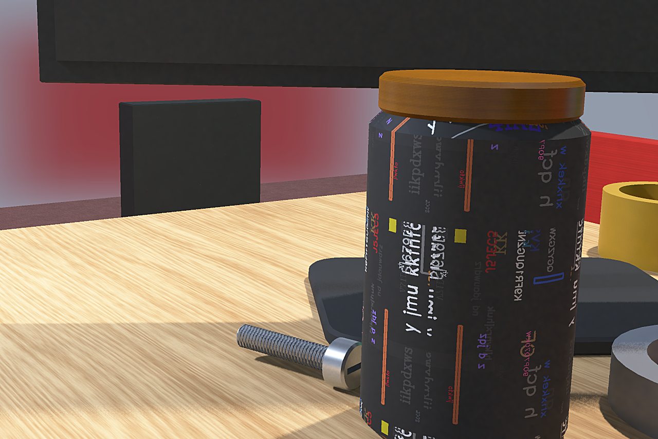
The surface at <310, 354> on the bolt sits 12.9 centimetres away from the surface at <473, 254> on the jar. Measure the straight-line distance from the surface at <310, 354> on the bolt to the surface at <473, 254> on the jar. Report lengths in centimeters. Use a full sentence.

Going straight from the surface at <310, 354> on the bolt to the surface at <473, 254> on the jar covers 12.9 centimetres.

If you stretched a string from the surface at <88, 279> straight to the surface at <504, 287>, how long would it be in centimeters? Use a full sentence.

As the crow flies, the surface at <88, 279> to the surface at <504, 287> is 34.2 centimetres.

